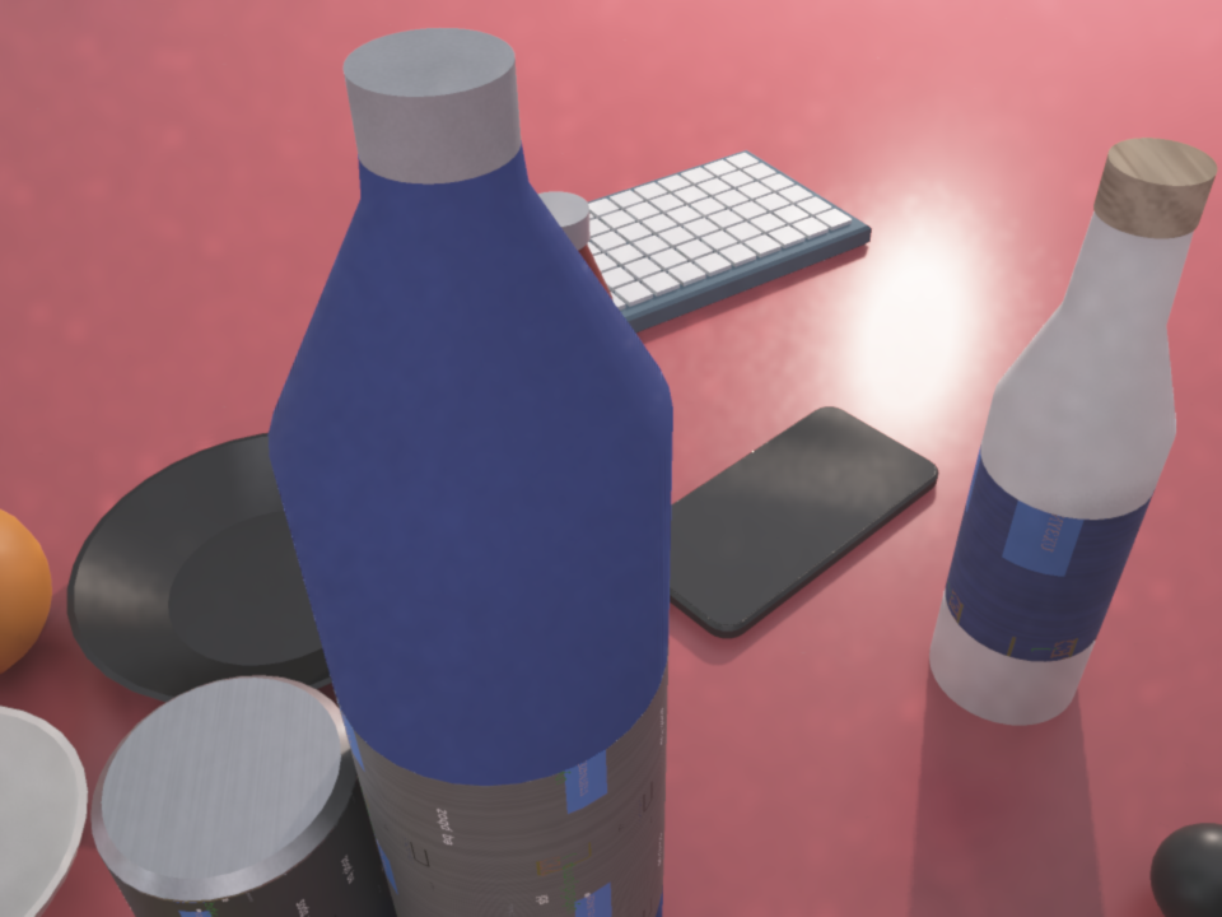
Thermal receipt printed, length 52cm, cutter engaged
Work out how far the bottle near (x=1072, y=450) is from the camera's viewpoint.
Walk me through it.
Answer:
Actual size: about 5.8 cm
Edge pixels: (993, 395), (1164, 462)
Size in pixels = sqrt((1164 - 993)^2 + (462 - 395)^2) = 184 px
Focal length: about 1170 px
Depth = focal length * actual size / size in pixels = 1170 * 5.8 / 184 = 36.9 cm
